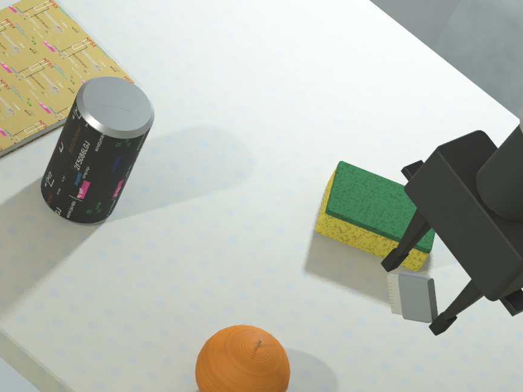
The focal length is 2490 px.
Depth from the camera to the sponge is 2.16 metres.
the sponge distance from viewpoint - 2.16 metres.
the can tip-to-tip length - 0.13 metres.
